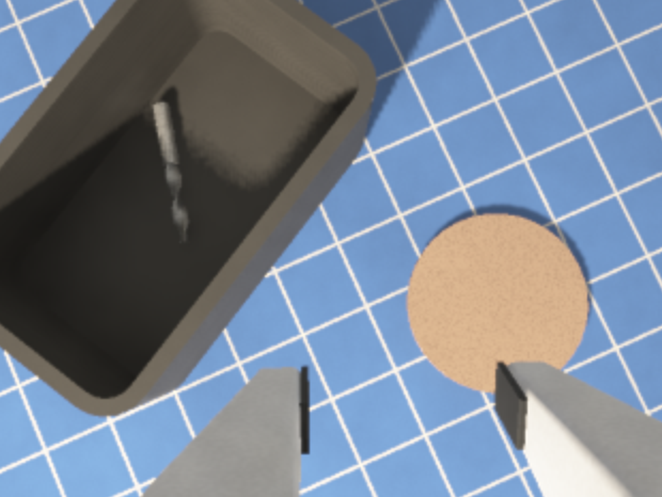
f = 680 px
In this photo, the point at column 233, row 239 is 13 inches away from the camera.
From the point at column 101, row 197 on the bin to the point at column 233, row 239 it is 2.7 inches.
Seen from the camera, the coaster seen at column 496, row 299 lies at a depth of 12.9 inches.
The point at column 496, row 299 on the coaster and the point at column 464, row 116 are 3.7 inches apart.
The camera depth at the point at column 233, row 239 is 13 inches.
